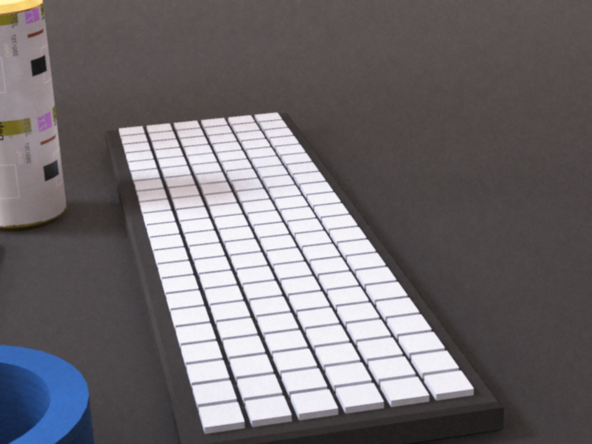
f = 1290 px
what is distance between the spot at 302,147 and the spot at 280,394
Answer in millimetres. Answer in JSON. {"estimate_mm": 331}
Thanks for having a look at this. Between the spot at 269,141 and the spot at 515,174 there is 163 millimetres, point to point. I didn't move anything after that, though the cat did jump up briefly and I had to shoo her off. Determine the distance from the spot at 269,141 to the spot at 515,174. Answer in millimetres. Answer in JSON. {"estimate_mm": 163}
